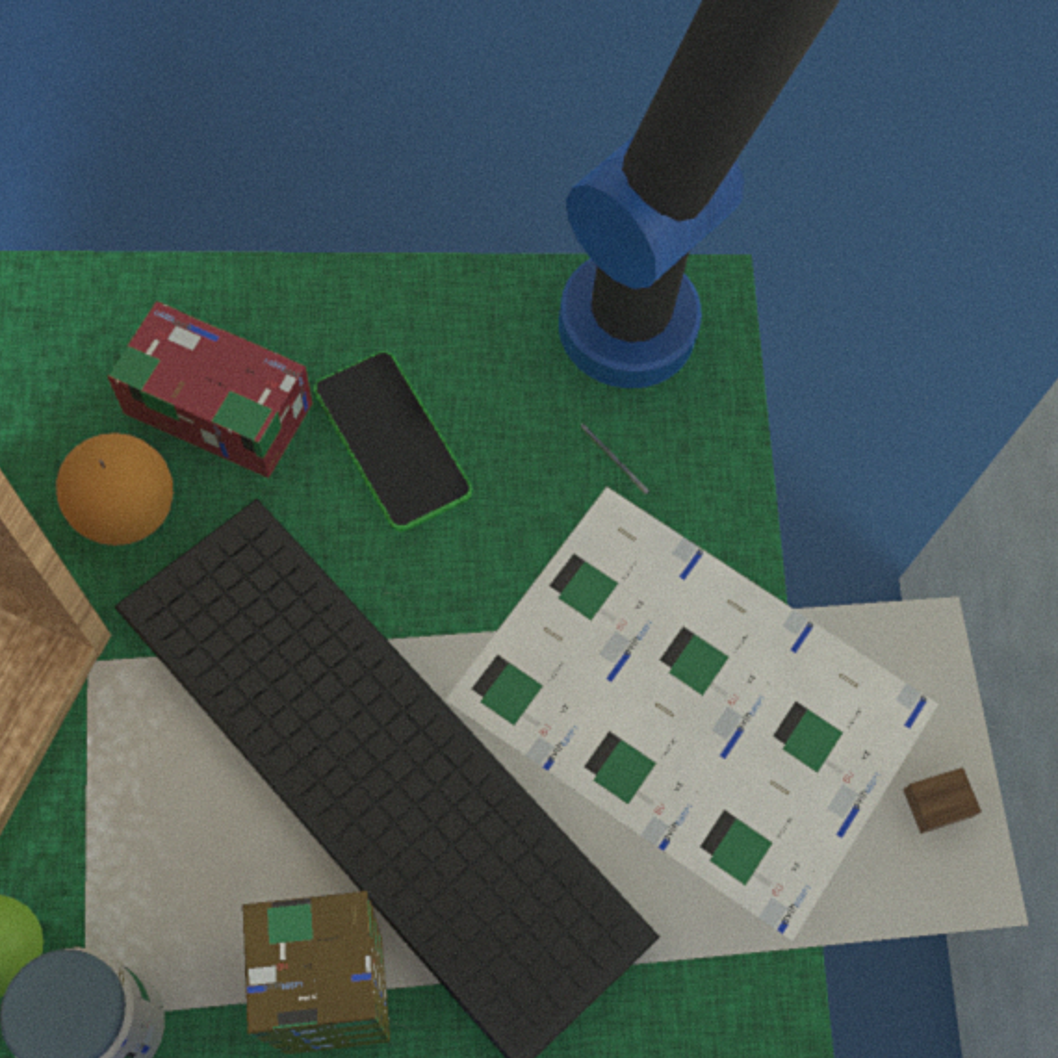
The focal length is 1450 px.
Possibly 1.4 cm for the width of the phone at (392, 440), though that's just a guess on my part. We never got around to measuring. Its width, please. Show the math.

Distance ≈ 111.1 cm
Opposite edges: (355, 461), (429, 419)
Apparent span = √((429 - 355)² + (461 - 419)²) = 85 px
Actual span = distance × apparent span / focal length = 111.1 × 85 / 1450 = 6.5 cm
